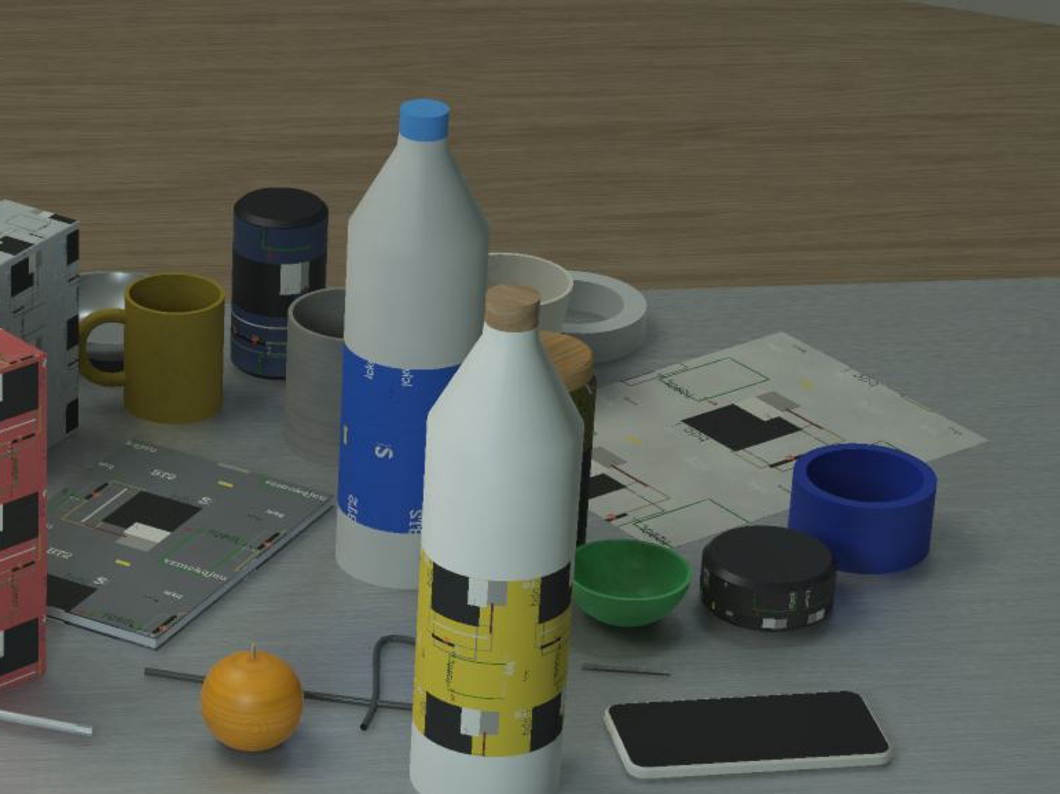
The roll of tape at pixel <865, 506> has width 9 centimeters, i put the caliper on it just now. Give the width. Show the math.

Actual size = 9.0 cm (from the question)
No estimate is needed, so the answer is 9.0 cm.
